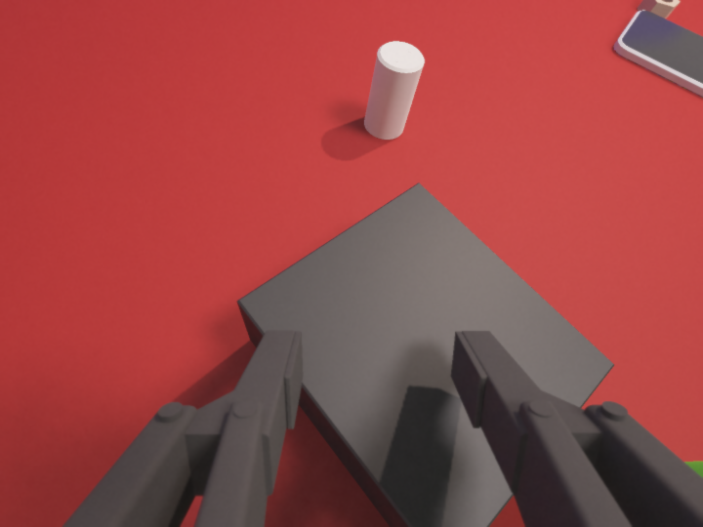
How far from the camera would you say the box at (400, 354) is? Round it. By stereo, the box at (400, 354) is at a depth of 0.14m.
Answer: 0.14m
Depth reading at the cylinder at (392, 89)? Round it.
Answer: about 0.22m
